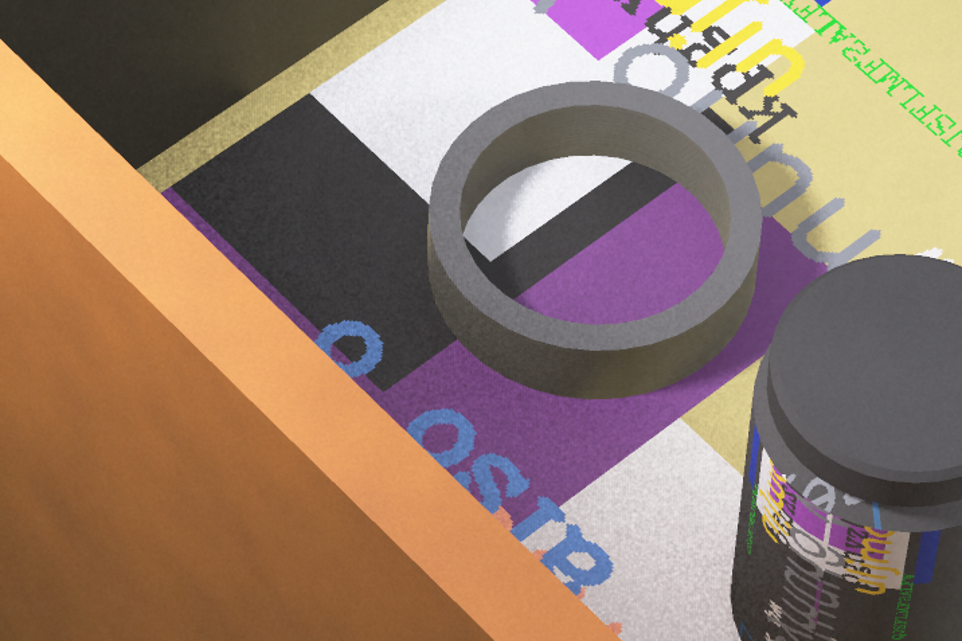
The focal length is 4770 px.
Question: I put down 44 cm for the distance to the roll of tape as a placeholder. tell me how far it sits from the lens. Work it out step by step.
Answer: Physical span ≈ 9.2 cm
Edges: (429, 239), (759, 239)
Span in pixels = 759 - 429 = 330 px
Distance = focal length · physical span / span in pixels = 4770 · 9.2 / 330 = 133.0 cm
